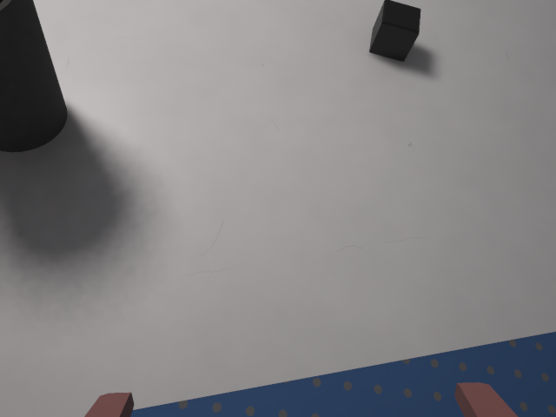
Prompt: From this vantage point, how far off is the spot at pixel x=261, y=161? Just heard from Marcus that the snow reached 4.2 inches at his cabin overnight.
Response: approx. 10.3 inches

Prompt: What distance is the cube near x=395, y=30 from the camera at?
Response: approx. 11.8 inches

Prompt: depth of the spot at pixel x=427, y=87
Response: approx. 12.4 inches

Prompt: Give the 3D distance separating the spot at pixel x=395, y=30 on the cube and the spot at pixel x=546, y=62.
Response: approx. 6.5 inches

